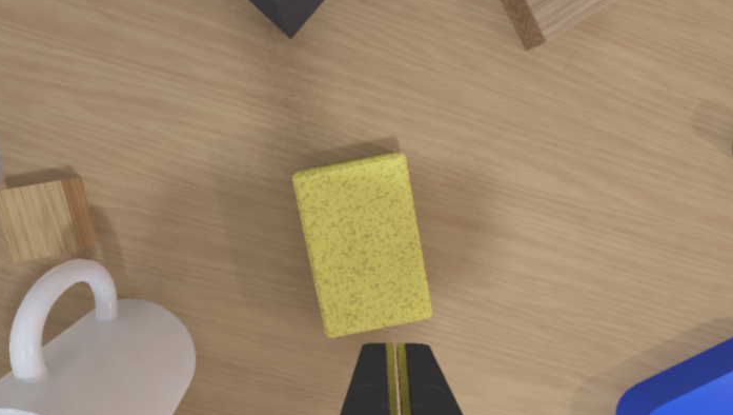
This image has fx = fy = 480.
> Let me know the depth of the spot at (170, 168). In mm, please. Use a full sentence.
The camera sees the spot at (170, 168) at a depth of 258mm.
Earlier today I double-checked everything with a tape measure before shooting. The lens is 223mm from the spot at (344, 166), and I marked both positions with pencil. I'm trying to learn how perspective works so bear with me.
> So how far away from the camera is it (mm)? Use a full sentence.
The spot at (344, 166) is at a depth of 223mm.
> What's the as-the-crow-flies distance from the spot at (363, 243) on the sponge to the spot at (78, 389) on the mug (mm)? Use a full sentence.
A straight line from the spot at (363, 243) on the sponge to the spot at (78, 389) on the mug would be 127mm long.
